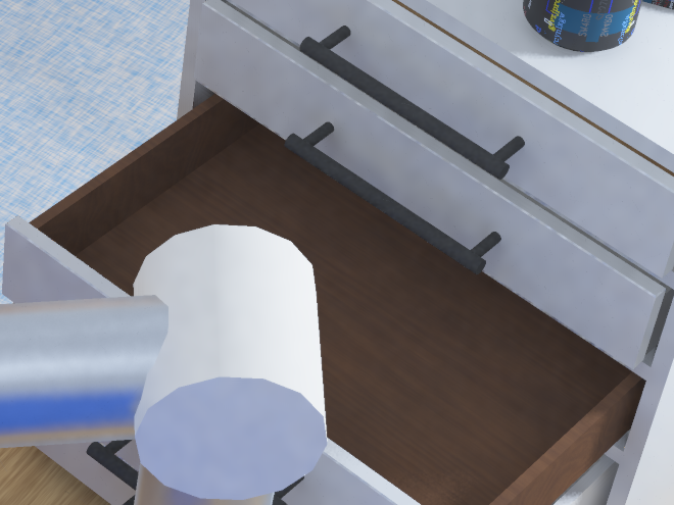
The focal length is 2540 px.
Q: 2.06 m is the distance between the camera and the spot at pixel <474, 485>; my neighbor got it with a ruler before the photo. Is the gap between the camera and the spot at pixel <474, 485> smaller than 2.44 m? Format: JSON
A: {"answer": true}
